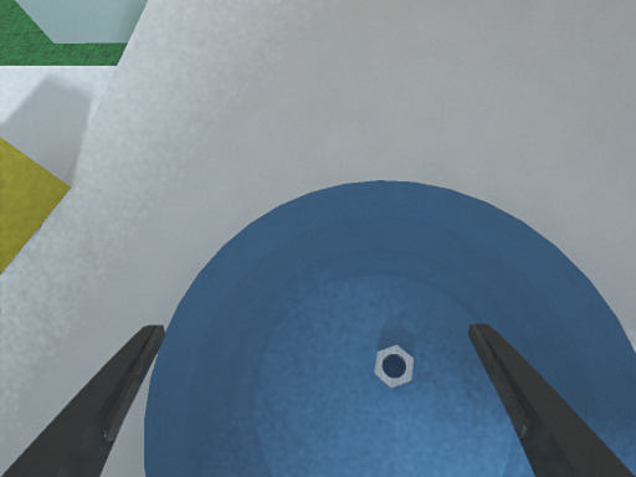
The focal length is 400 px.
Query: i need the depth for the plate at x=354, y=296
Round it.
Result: 16 cm
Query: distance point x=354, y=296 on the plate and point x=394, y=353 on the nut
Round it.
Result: 3 cm
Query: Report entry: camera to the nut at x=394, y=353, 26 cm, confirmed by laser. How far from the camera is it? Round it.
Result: 26 cm
